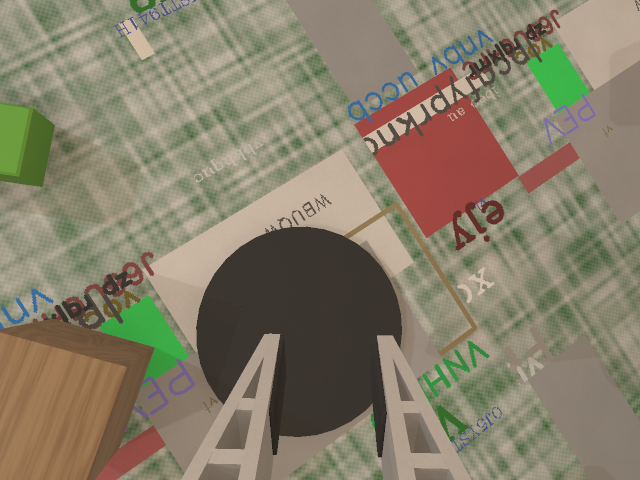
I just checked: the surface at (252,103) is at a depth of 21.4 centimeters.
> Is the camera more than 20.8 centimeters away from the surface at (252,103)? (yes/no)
yes
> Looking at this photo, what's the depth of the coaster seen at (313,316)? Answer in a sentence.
The coaster seen at (313,316) is at a depth of 20.5 centimeters.
